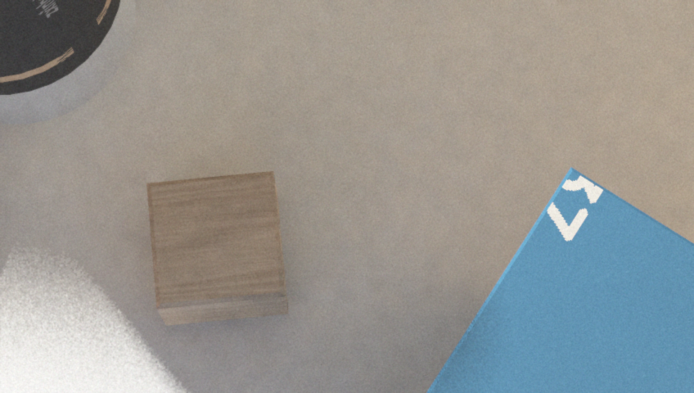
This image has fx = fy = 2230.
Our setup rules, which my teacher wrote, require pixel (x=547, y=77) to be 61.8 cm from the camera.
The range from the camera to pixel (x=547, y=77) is 73.5 cm.
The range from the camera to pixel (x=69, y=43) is 66.9 cm.
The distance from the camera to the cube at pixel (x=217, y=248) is 68.4 cm.
